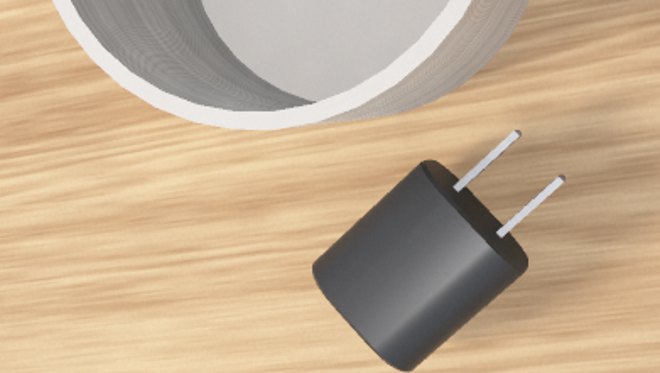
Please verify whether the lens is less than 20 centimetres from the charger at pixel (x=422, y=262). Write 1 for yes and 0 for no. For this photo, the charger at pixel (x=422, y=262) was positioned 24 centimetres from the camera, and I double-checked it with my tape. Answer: 0
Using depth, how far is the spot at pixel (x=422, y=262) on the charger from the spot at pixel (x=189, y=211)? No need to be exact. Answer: 7 centimetres
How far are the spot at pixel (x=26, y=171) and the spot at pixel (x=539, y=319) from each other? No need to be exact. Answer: 13 centimetres
